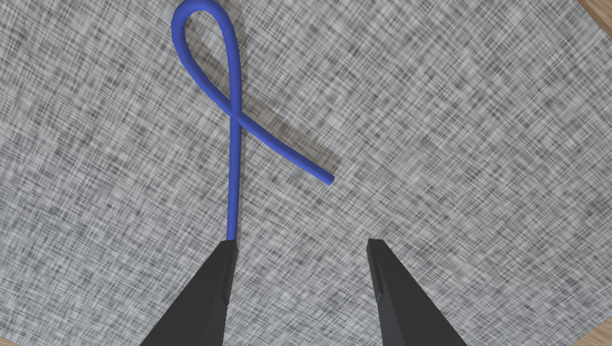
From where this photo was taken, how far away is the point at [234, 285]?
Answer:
About 21.1 centimeters
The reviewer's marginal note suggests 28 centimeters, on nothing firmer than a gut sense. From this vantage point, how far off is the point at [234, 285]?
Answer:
About 21.1 centimeters
